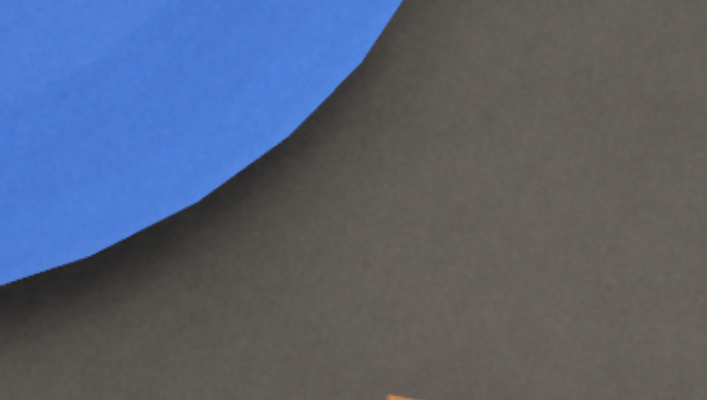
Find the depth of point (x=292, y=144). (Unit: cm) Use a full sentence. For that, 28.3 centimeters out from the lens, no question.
The distance between the lens and point (x=292, y=144) is 28.3 centimeters.
